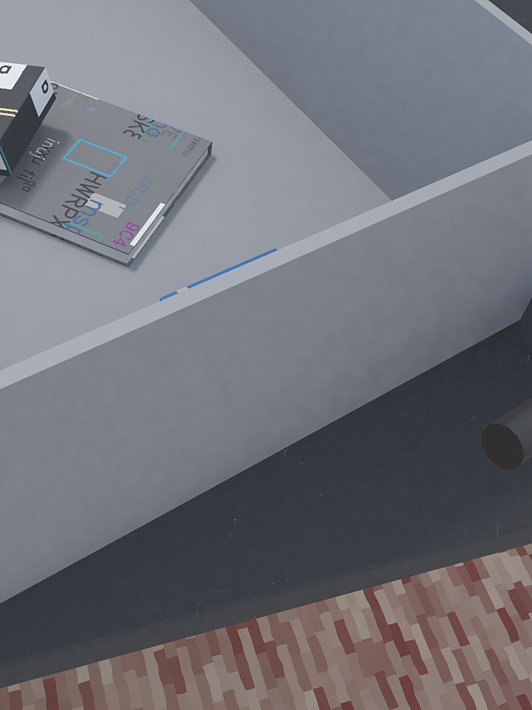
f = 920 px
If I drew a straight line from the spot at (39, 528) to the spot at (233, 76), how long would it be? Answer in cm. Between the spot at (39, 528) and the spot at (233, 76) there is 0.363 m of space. 36.3 cm
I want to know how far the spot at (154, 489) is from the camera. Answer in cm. 39.1 cm
